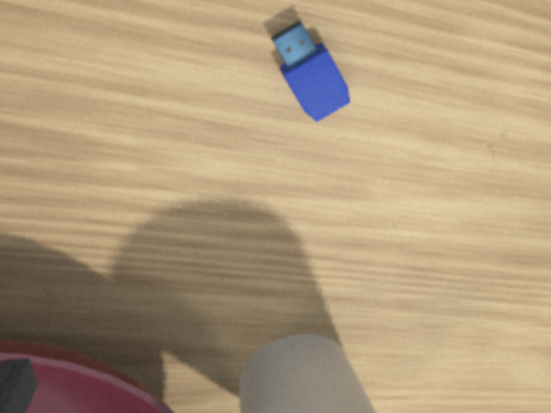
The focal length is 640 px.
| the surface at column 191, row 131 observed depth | 23.7 cm |
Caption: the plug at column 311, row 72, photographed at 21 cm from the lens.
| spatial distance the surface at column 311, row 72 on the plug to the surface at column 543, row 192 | 12.6 cm |
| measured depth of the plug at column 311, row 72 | 21 cm |
